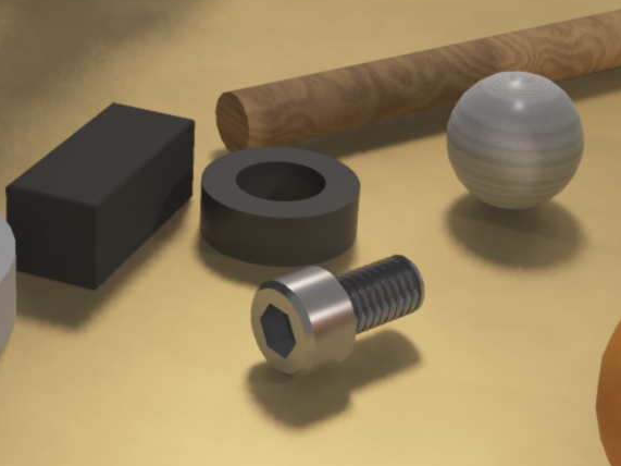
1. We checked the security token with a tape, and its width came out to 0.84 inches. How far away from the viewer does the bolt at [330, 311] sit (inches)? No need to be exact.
About 21 inches
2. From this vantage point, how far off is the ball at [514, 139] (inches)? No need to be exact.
About 25 inches
